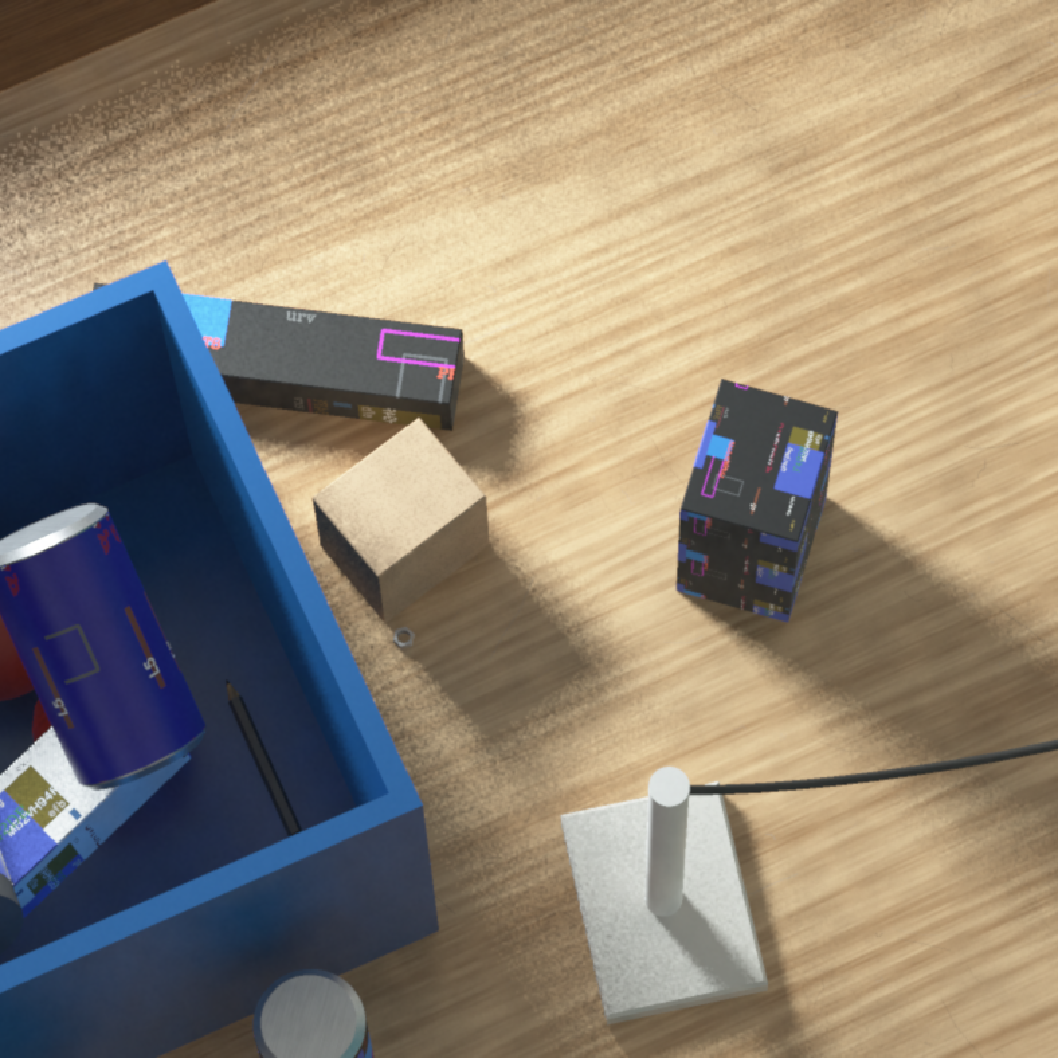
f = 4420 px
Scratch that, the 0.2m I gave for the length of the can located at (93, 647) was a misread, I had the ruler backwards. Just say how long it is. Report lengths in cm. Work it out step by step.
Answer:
Depth ≈ 205.9 cm
Opposite edges: (35, 522), (150, 773)
Apparent span = sqrt((150 - 35)^2 + (773 - 522)^2) = 276 px
Actual span = depth * apparent span / focal length = 205.9 * 276 / 4420 = 12.9 cm
